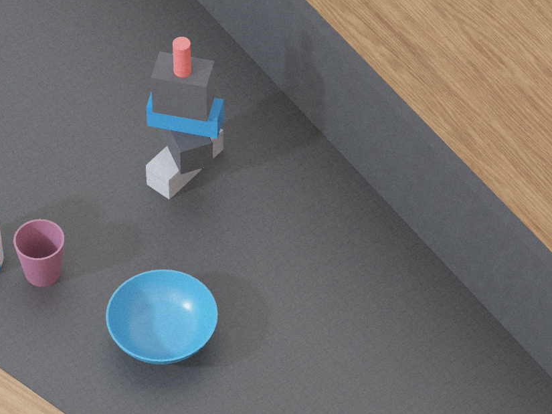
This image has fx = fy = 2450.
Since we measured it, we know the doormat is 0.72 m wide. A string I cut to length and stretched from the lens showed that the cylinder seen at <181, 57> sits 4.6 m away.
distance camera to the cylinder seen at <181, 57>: 4.6 m
